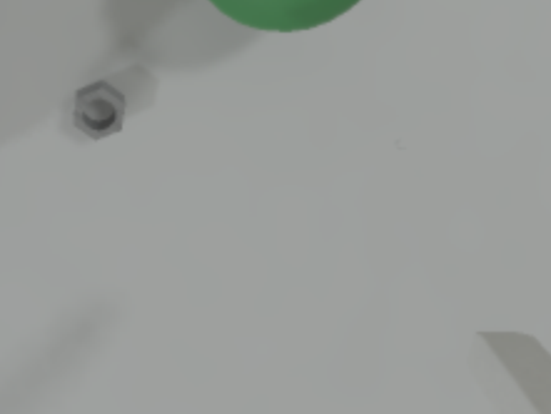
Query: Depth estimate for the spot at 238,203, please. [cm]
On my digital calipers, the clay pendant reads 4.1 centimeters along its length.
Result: Approximately 20.4 centimeters.
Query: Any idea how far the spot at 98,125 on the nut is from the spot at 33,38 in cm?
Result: I get 2.8 centimeters.
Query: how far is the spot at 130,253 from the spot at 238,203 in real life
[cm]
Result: Roughly 3.5 centimeters.
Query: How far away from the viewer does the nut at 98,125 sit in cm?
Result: Approximately 17.8 centimeters.
